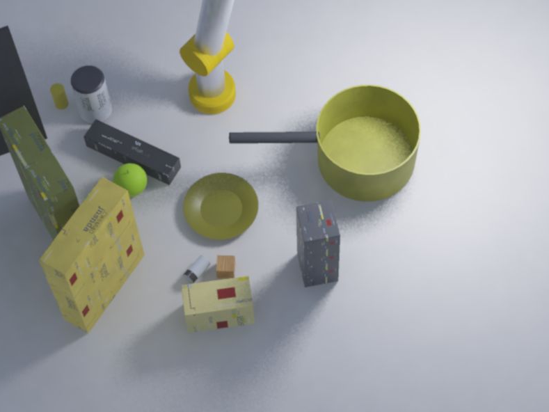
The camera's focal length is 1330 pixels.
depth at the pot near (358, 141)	2.64 m
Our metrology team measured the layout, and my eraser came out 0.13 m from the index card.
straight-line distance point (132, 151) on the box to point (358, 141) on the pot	0.45 m
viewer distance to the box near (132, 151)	2.6 m
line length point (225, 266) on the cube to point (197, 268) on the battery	0.05 m
